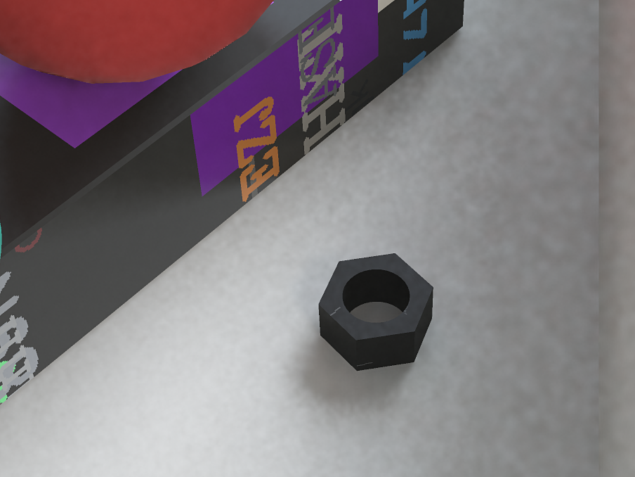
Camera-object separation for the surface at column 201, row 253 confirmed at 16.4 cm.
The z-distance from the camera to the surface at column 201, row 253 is 16.4 cm.
